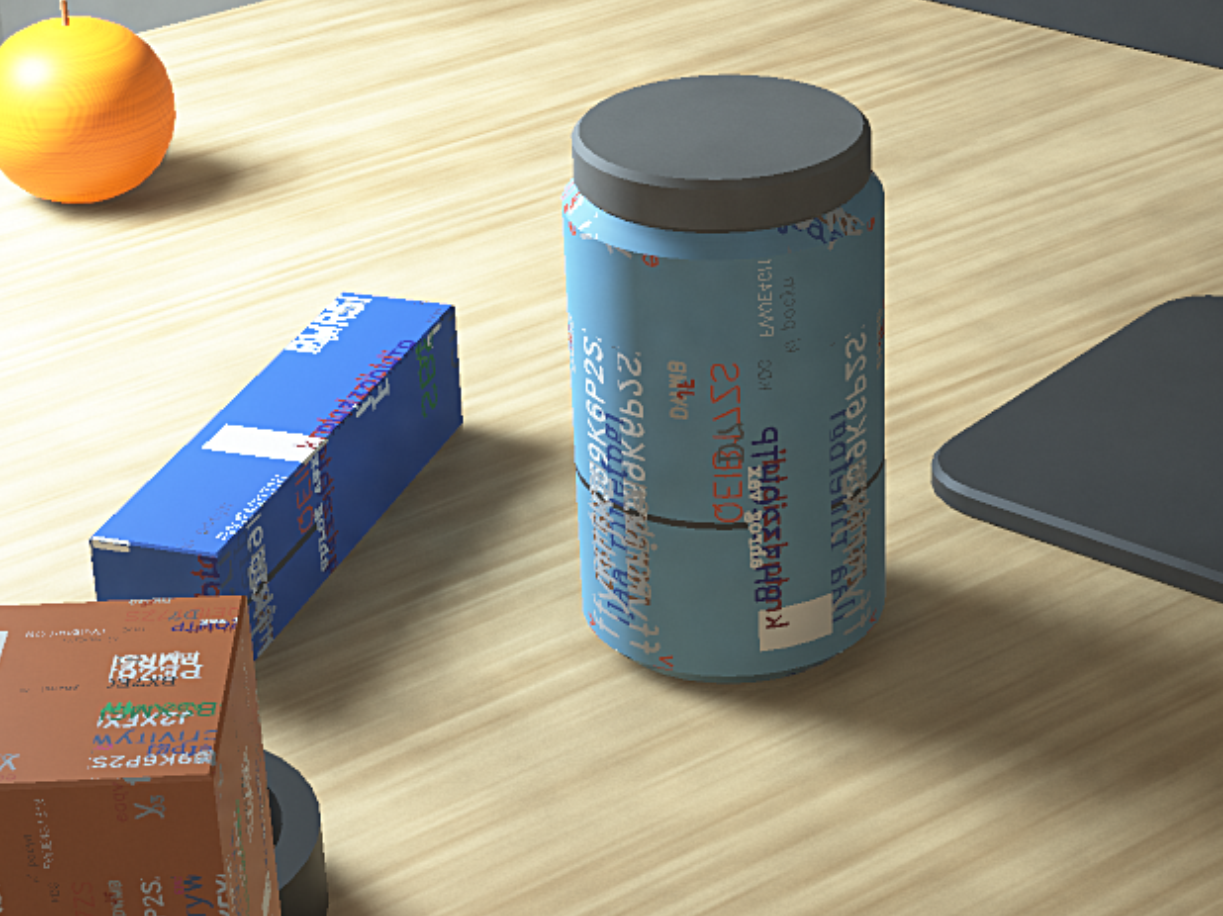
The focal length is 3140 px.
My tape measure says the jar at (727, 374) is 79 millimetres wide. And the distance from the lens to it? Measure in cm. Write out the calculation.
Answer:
Physical size ≈ 7.9 cm (as stated)
Edges: (572, 379), (883, 379)
Apparent size = 883 - 572 = 311 px
Depth = focal length × physical size / apparent size = 3140 × 7.9 / 311 = 79.8 cm
